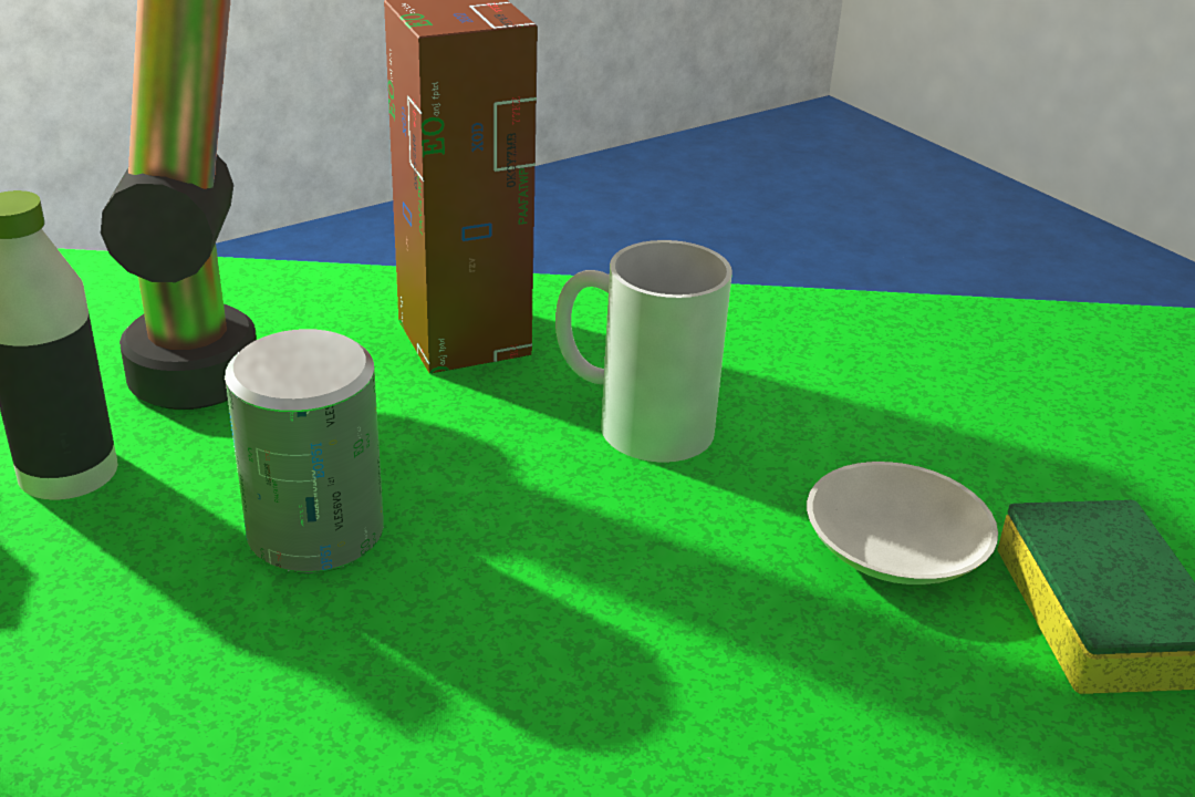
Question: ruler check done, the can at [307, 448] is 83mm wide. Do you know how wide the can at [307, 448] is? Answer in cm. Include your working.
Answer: Physical size ≈ 8.3 cm (your figure)
No estimate is needed, so the answer is 8.3 cm.
